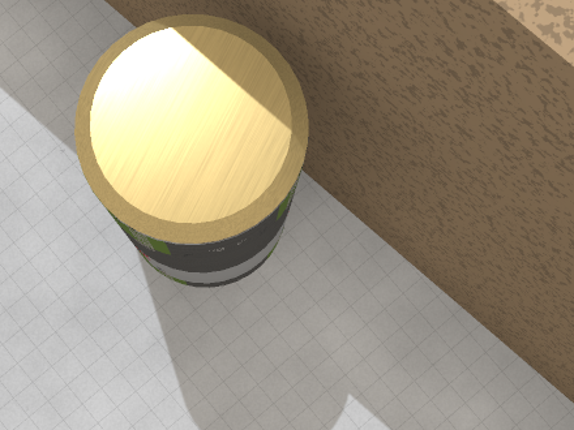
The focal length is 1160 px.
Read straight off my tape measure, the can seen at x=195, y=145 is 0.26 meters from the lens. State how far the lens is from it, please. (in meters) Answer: It's 0.26 meters away.
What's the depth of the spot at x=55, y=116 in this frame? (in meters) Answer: That's 0.397 meters.
